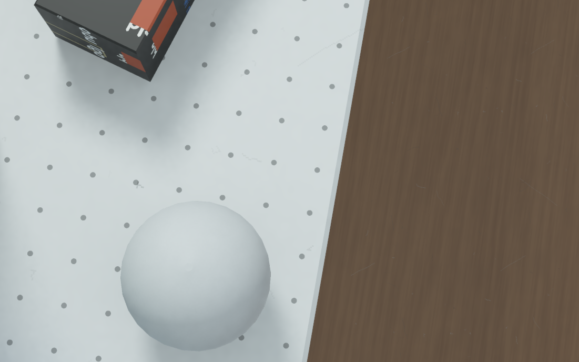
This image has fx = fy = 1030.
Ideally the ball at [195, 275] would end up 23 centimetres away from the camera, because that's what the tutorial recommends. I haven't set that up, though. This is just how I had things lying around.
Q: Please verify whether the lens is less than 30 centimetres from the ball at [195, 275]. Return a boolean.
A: False
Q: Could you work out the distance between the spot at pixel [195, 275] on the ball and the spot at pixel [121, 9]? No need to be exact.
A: 11 centimetres
